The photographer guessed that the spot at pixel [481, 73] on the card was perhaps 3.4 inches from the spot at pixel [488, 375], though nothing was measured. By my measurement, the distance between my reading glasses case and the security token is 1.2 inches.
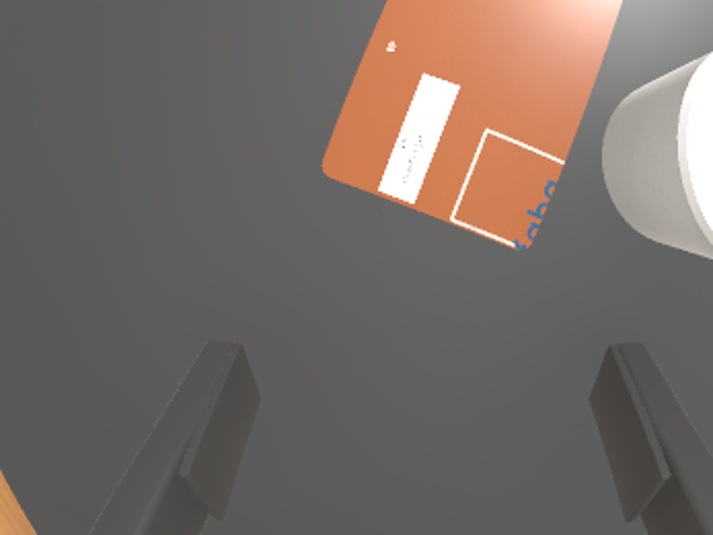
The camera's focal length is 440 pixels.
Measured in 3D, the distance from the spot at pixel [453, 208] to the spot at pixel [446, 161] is 0.4 inches.
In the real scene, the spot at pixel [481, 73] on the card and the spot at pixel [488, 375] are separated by 3 inches, point to point.
